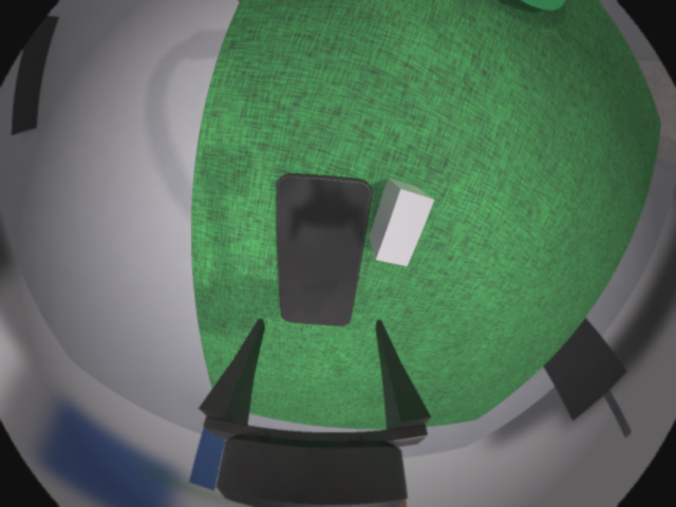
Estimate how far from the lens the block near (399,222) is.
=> Approx. 14 cm.
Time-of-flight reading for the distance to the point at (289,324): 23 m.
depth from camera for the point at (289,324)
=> About 23.1 cm, going by the photo. Is 23 m a typo?
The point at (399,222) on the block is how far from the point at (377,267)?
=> Approx. 6.6 cm.
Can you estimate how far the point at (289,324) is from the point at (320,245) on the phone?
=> Approx. 10.3 cm.
